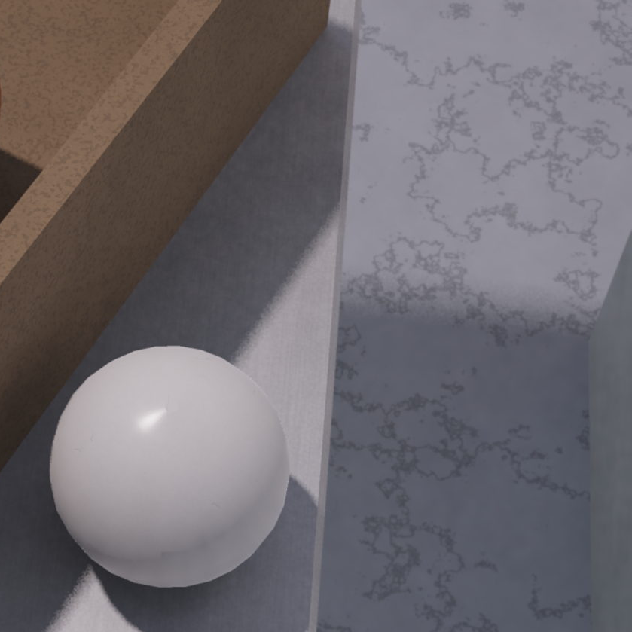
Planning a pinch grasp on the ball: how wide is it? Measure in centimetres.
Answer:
5.5 centimeters
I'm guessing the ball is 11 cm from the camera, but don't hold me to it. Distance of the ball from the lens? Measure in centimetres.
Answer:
41.7 centimeters
